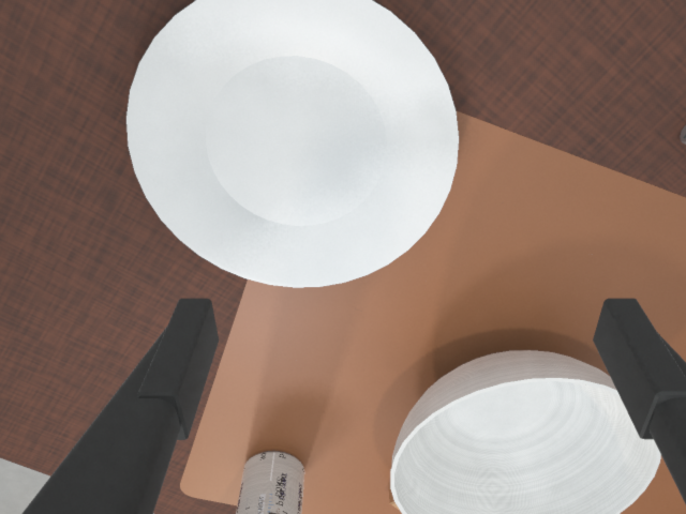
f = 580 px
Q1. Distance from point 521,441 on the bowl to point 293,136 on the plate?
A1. 32.5 centimeters

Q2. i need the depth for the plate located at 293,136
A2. 34 centimeters

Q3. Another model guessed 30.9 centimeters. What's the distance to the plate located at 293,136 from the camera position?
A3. 34 centimeters

